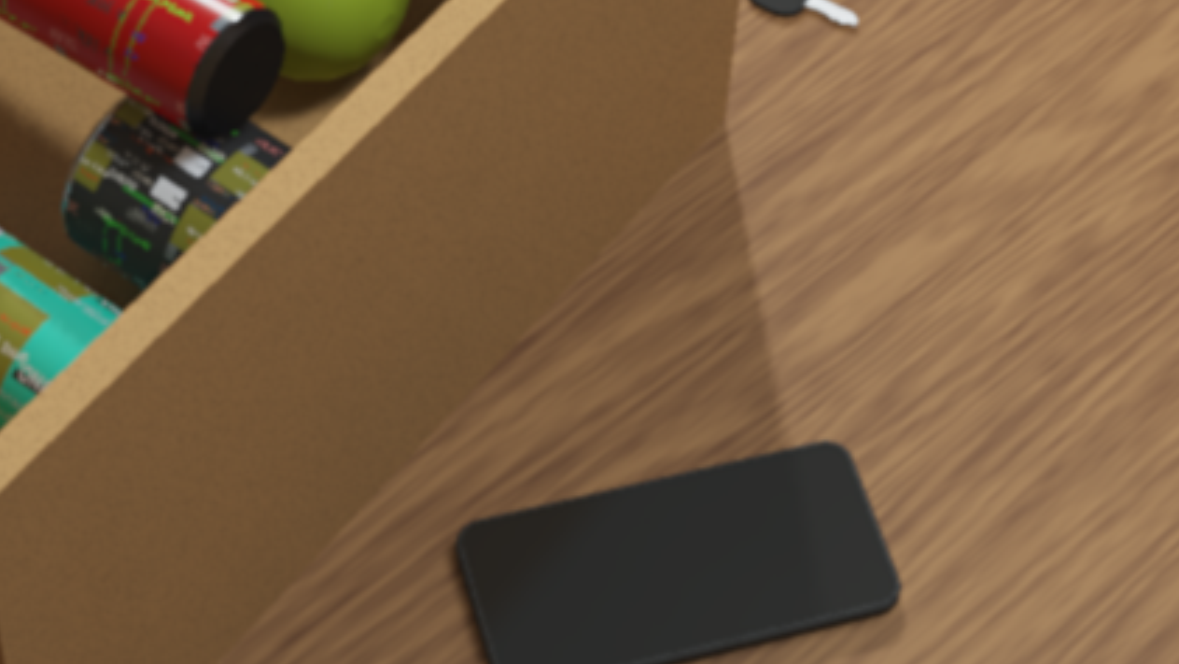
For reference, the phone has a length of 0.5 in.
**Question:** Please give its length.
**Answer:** 0.5 in can't be right. It looks like about 0.5ft.

